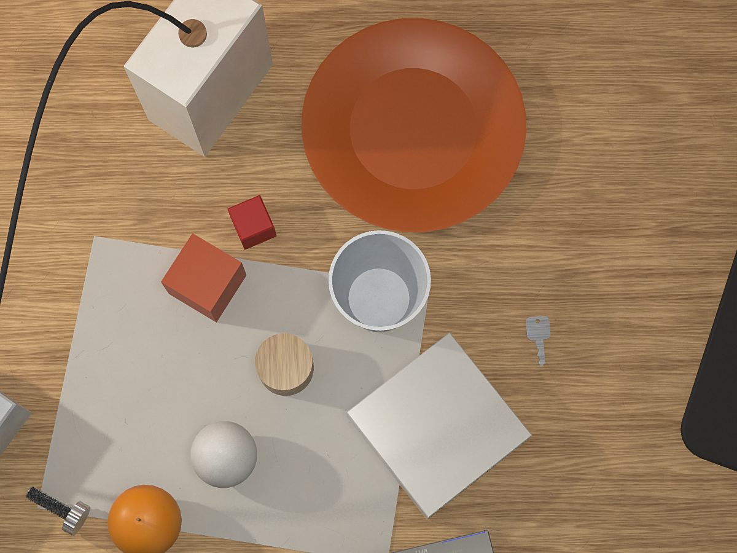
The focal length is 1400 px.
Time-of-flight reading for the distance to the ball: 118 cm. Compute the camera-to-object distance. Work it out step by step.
Depth ≈ 118.0 cm (given)
So the depth is 118.0 cm.
